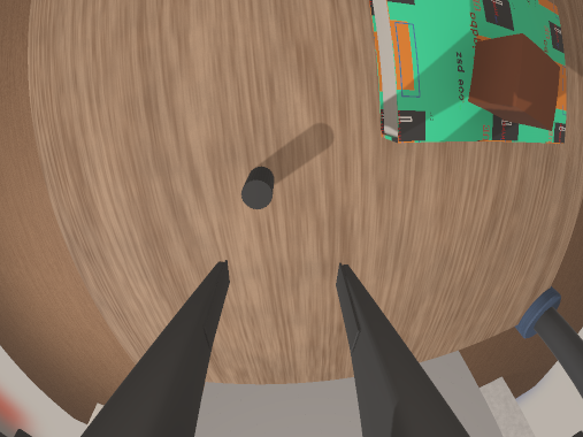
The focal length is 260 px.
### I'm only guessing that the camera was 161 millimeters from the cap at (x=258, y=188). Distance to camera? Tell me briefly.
Seen from the camera, the cap at (x=258, y=188) lies at a depth of 133 millimeters.

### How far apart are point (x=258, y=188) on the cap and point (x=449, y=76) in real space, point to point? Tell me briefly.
Point (x=258, y=188) on the cap and point (x=449, y=76) are 126 millimeters apart.

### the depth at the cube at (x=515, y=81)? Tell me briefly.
The distance between the lens and the cube at (x=515, y=81) is 77 millimeters.

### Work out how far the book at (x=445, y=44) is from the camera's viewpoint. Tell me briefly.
Relative to the camera, the book at (x=445, y=44) sits at a depth of 102 millimeters.

